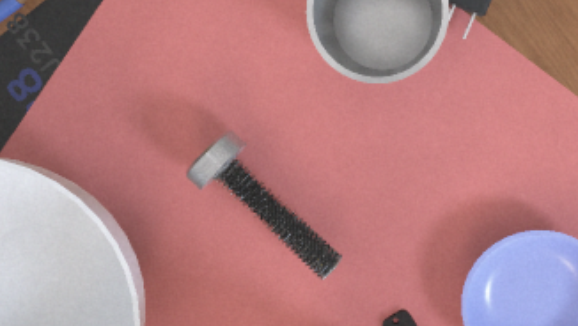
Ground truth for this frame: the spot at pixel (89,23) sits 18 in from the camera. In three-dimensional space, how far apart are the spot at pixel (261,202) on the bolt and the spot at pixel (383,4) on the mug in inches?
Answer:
about 6 in
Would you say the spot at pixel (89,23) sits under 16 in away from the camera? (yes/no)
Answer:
no
